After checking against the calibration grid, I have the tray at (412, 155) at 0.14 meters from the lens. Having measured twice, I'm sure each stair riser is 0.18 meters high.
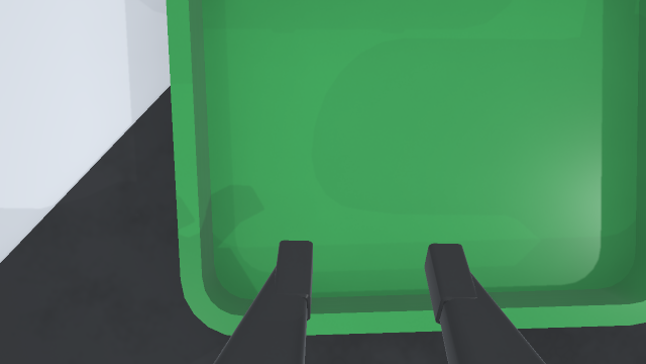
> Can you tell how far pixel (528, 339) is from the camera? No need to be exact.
0.15 meters
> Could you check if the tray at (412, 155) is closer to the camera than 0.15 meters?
Yes
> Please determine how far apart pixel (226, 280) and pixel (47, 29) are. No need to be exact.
0.1 meters
